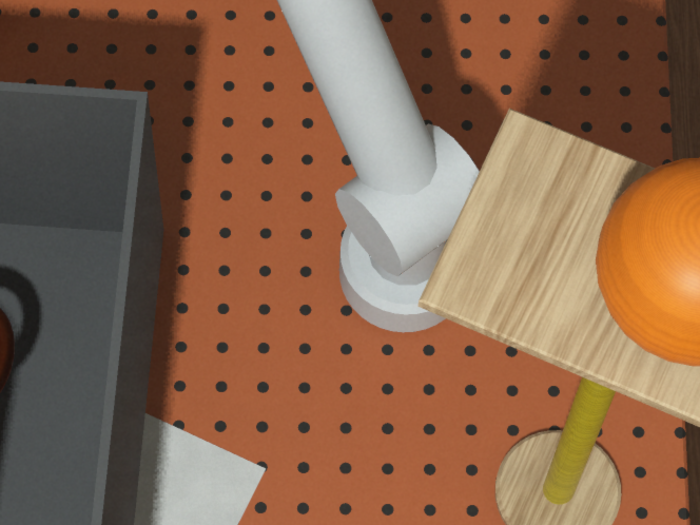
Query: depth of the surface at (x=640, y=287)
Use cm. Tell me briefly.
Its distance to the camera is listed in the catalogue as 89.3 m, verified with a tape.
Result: 89.3 m can't be right. It looks like about 89.3 cm.
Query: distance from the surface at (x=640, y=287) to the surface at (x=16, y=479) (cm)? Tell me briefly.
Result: Approximately 45.3 cm.
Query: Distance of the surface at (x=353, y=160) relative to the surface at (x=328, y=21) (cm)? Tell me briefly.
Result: 8.6 cm
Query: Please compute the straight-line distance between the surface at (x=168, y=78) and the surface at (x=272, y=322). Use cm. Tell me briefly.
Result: roughly 15.3 cm
